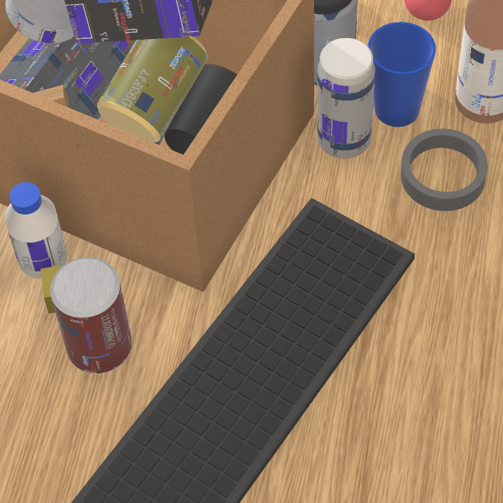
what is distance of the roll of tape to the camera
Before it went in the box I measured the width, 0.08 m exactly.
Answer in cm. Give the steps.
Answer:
Real size ~ 8.0 cm (from the question)
Opposite edges: (401, 165), (486, 174)
Size in the image = sqrt((486 - 401)**2 + (174 - 165)**2) = 85 px
Focal length ~ 1460 px
Distance = focal length * real size / size in the image = 1460 * 8.0 / 85 = 137.4 cm
